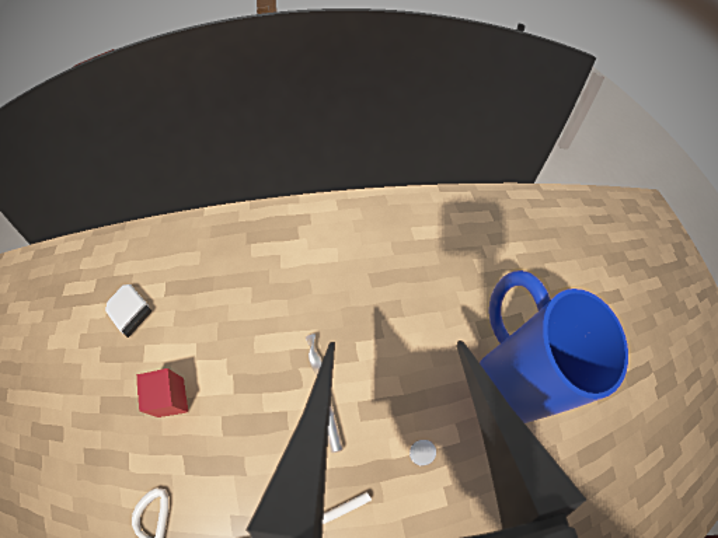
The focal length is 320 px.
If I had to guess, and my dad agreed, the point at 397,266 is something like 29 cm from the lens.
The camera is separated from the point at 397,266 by 28 cm.
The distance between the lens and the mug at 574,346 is 19 cm.
